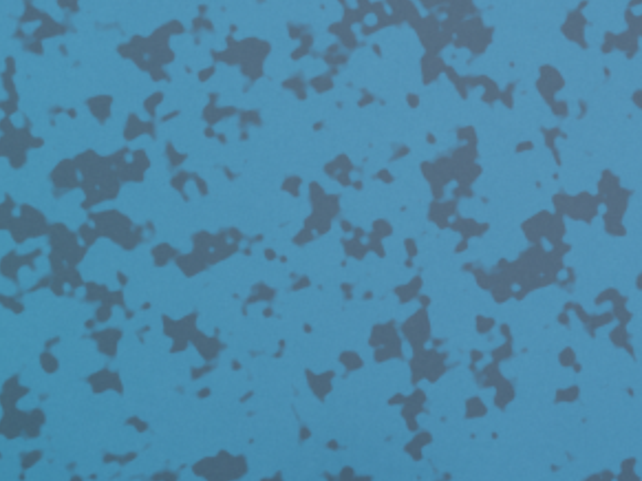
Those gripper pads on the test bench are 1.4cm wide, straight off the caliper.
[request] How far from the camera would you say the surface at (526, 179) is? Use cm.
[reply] ~19.3cm
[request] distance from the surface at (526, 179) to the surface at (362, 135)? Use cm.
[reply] ~2.4cm
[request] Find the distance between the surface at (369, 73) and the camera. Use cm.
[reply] ~19.1cm
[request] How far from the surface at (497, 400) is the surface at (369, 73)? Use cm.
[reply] ~4.8cm
